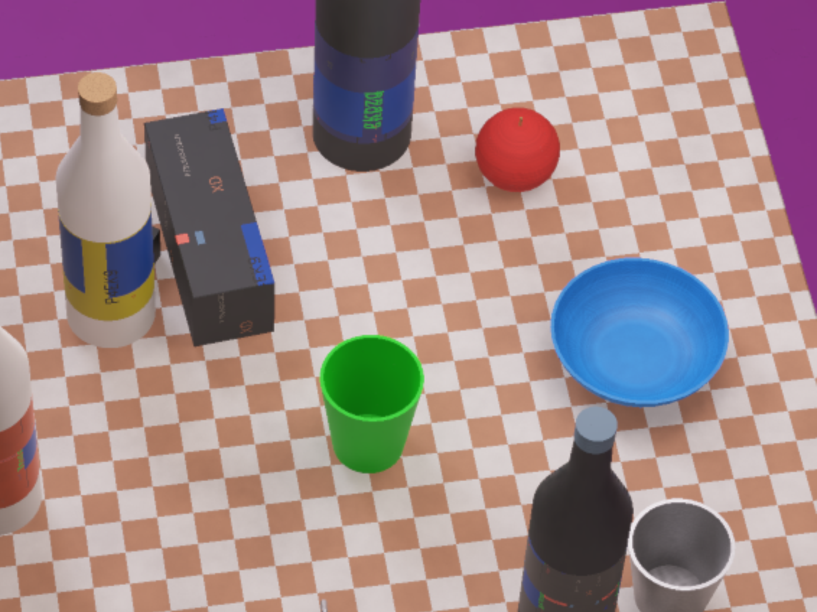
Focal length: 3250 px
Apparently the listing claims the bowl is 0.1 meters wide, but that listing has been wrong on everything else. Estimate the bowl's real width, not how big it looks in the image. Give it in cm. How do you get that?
Distance from the camera ≈ 272.1 cm
Edges: (552, 331), (728, 331)
Apparent span = 728 − 552 = 176 px
Physical span = distance from the camera × apparent span ÷ focal length = 272.1 × 176 ÷ 3250 = 14.7 cm
